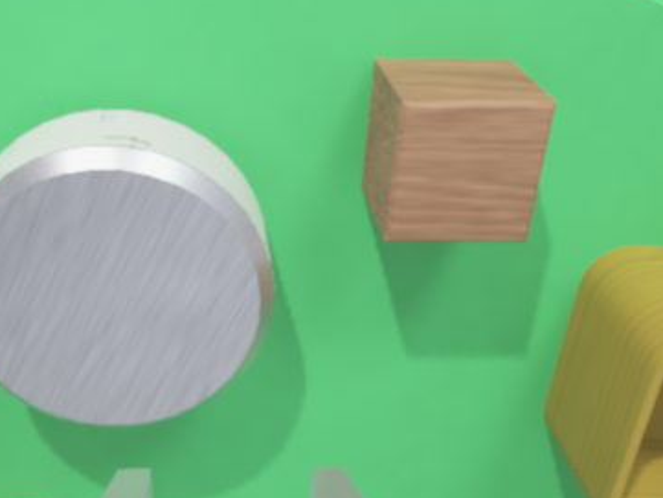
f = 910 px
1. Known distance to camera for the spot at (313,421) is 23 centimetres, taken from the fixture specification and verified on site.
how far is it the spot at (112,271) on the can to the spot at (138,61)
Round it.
4 centimetres.
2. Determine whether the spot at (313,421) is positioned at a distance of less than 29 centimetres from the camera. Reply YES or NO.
YES.
